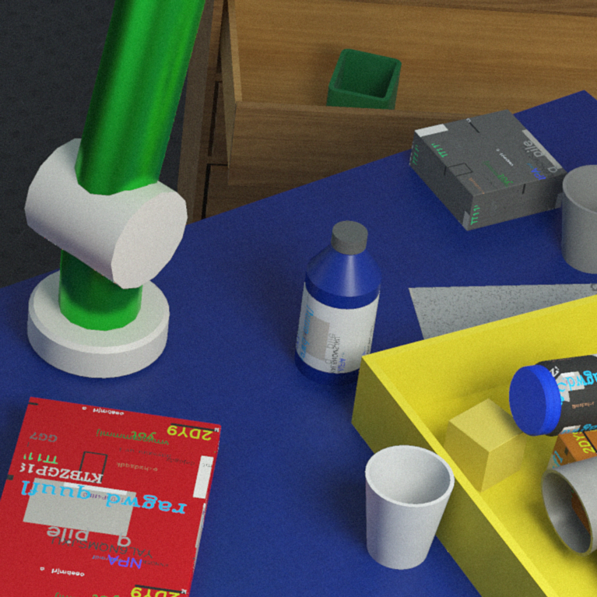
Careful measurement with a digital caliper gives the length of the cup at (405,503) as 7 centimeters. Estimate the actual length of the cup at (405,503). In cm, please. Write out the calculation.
True size = 7.0 cm (as stated)
No estimate is needed, so the answer is 7.0 cm.
